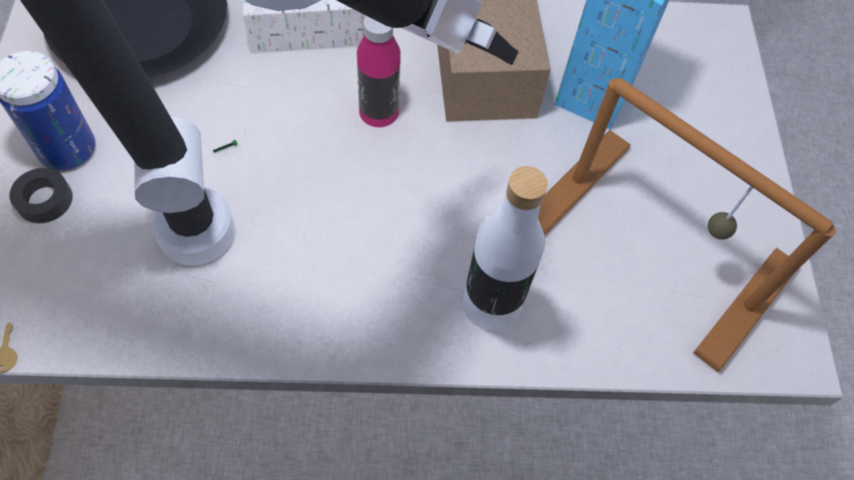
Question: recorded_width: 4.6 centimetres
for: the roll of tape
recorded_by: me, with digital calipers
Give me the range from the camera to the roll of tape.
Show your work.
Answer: Real size ≈ 4.6 cm (your figure)
Edge pixels: (17, 211), (65, 180)
Size in the image = √((65 - 17)² + (211 - 180)²) = 57 px
Focal length ≈ 800 px
Distance from the camera = focal length · real size / size in the image = 800 · 4.6 / 57 = 64.6 cm
